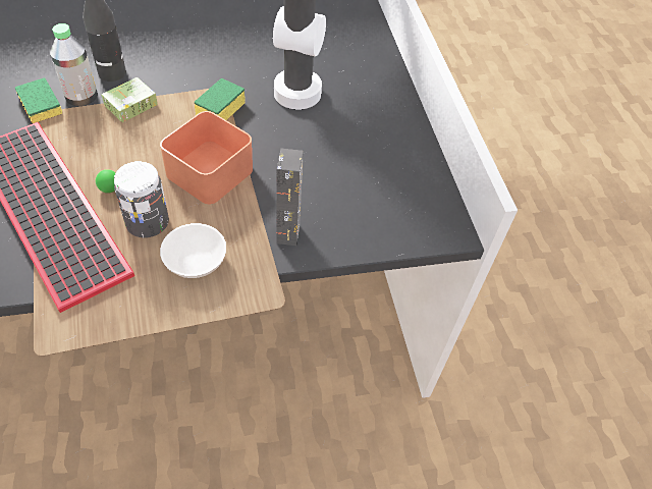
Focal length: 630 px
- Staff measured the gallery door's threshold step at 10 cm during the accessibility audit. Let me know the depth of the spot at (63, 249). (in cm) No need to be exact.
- 104 cm.
